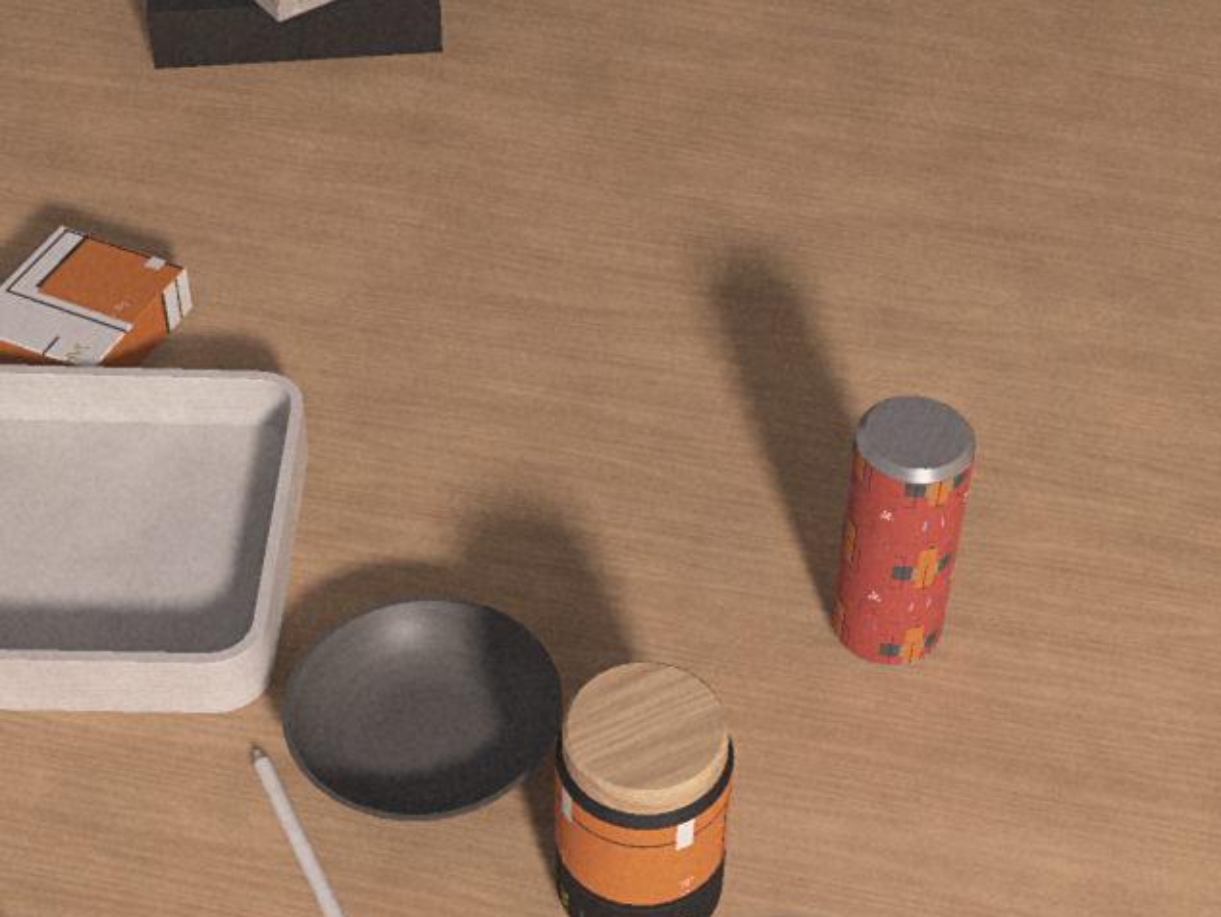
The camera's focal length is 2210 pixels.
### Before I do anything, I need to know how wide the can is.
~0.05 m

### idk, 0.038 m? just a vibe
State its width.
~0.05 m

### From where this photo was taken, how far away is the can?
~0.971 m

